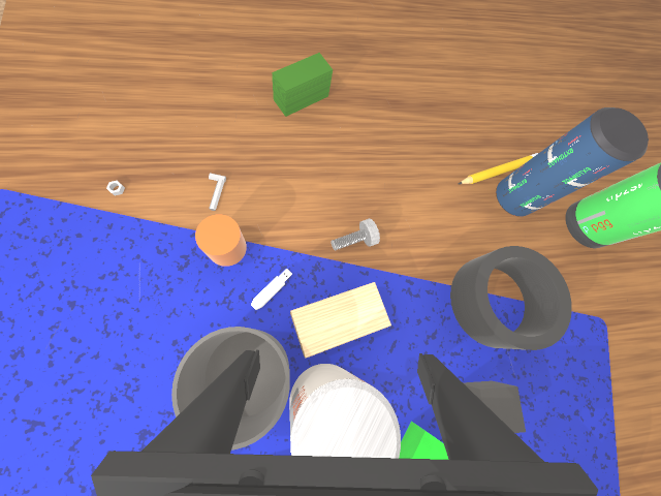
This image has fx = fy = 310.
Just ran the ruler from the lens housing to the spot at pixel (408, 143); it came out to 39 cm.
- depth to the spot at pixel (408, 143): 39 cm
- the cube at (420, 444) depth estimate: 27 cm
